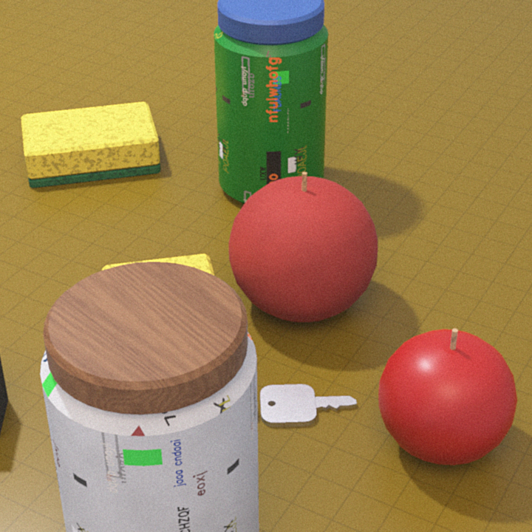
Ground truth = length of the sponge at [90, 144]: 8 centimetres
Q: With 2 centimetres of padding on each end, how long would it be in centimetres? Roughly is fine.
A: 12 centimetres
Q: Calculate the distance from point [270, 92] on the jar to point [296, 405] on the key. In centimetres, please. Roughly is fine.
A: ~18 centimetres
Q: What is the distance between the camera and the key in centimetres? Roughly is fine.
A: ~51 centimetres
